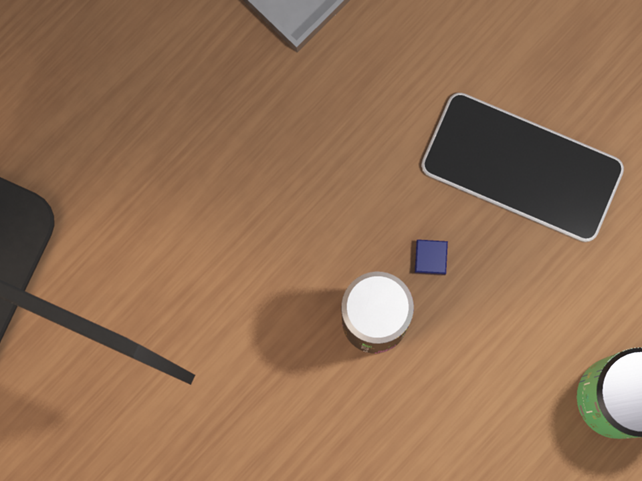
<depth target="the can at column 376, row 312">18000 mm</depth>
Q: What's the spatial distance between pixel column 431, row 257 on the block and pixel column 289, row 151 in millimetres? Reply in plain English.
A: Close to 146 mm.
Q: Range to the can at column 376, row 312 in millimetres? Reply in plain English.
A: It looks closer to 1298 mm, so I'd double-check that 18000 mm.
